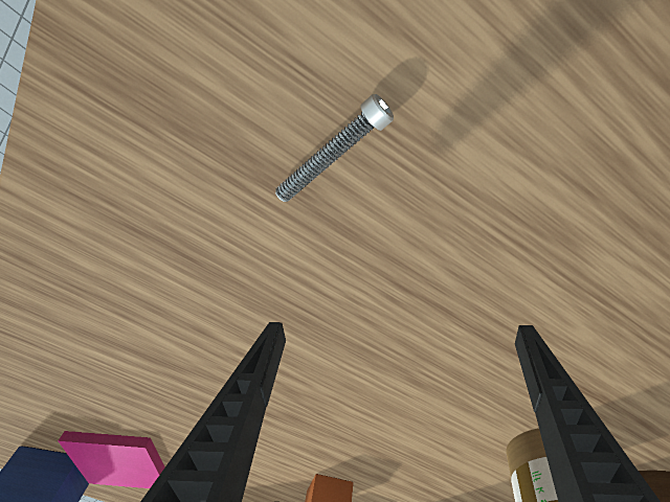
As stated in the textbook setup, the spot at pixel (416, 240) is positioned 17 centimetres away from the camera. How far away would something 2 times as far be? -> 34 centimetres.
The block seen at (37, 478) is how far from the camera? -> Approx. 29.8 centimetres.
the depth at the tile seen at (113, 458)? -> Approx. 29.6 centimetres.
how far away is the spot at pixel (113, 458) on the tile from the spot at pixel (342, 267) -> Approx. 22.5 centimetres.
